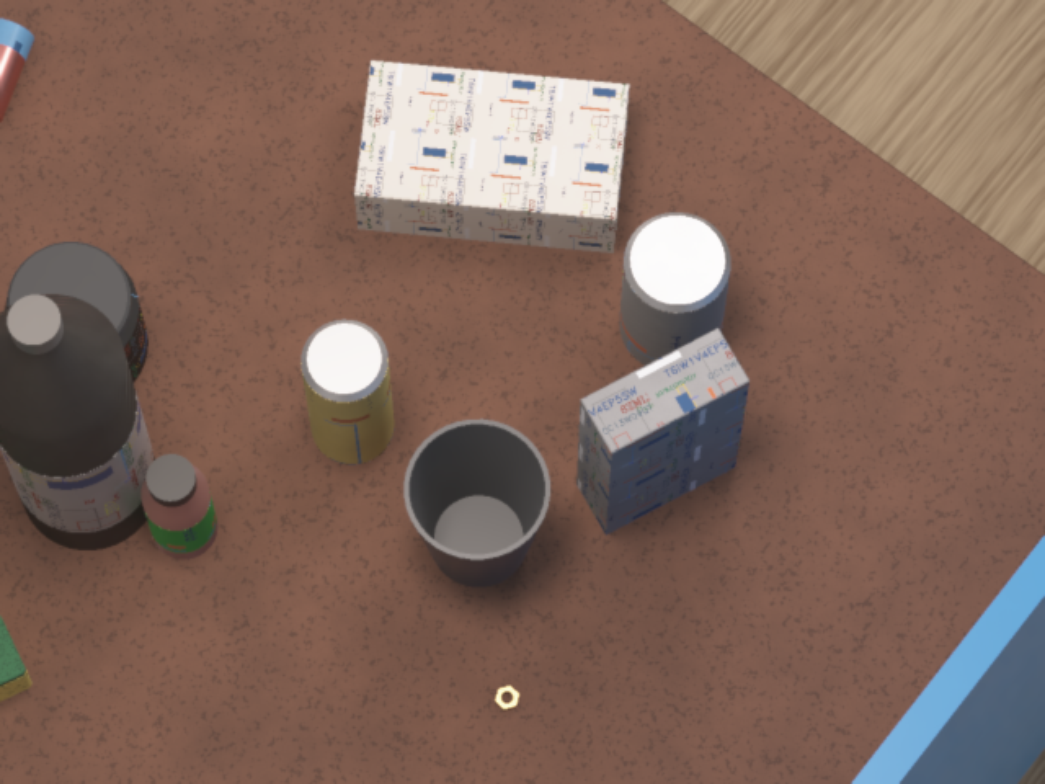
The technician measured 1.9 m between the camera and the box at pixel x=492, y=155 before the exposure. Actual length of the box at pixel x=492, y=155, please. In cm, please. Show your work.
Distance from the camera ≈ 190.0 cm, as given
Endpoints: (361, 144), (621, 168)
Span in pixels = √((621 − 361)² + (168 − 144)²) = 261 px
Focal length ≈ 4030 px
True span = distance from the camera × span in pixels ÷ focal length = 190.0 × 261 ÷ 4030 = 12.3 cm
